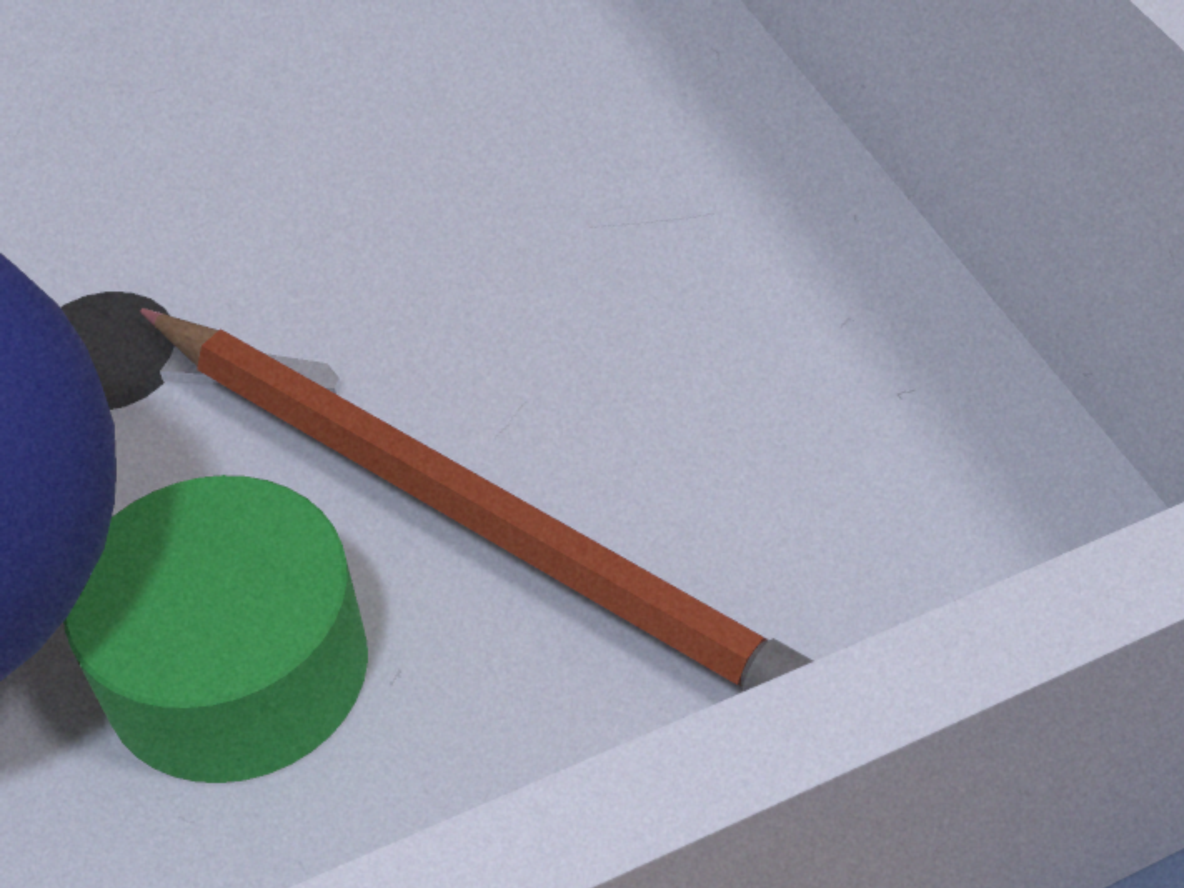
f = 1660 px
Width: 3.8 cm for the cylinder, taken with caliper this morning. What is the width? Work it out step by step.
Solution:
Real span ≈ 3.8 cm (as stated)
There's nothing to calculate: the width is 3.8 cm.
